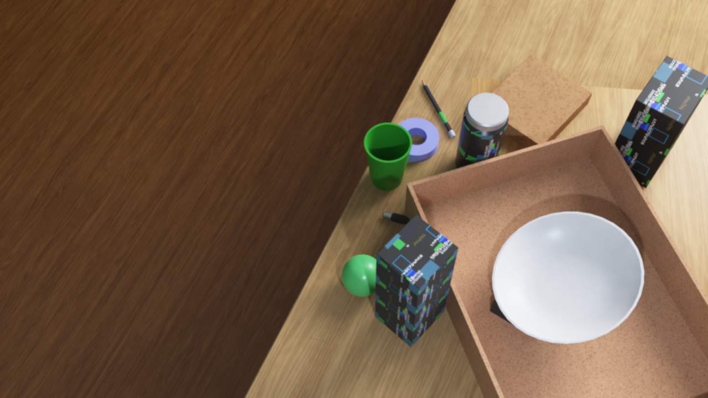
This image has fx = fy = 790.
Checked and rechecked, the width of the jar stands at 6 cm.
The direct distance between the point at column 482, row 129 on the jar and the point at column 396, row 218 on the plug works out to 18 cm.
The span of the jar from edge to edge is 6 cm.
